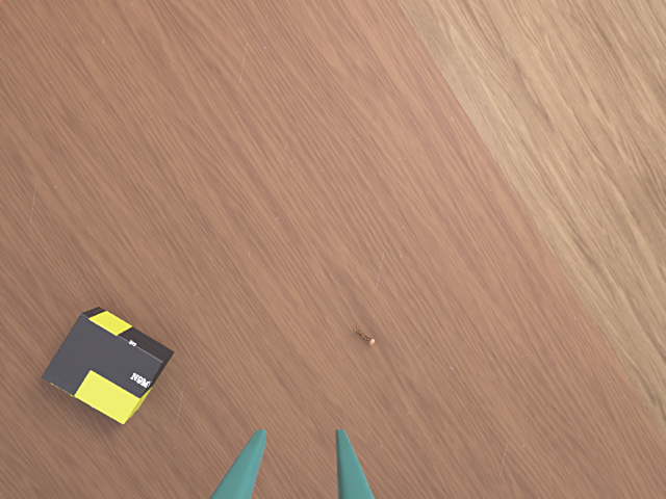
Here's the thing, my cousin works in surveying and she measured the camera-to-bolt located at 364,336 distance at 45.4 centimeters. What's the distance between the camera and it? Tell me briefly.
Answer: The stated value is 45.4 centimeters.
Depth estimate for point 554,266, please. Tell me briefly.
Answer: It's 46.5 centimeters away.
